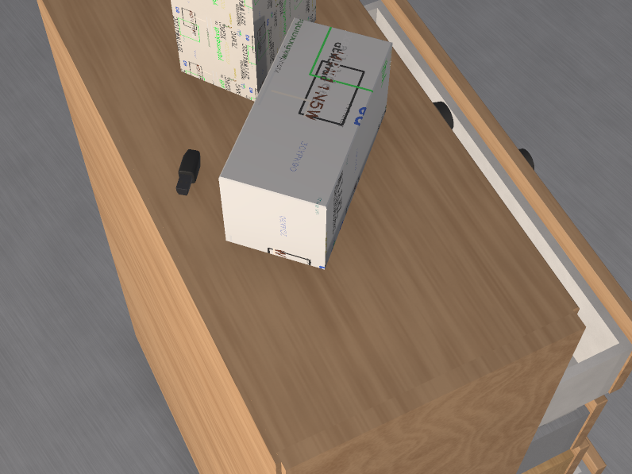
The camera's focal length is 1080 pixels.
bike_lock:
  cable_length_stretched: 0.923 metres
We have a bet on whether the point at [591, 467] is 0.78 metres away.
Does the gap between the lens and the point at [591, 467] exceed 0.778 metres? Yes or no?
yes
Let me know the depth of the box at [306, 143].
0.655 metres
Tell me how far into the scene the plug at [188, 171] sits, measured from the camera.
0.716 metres
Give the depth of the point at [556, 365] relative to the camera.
0.705 metres
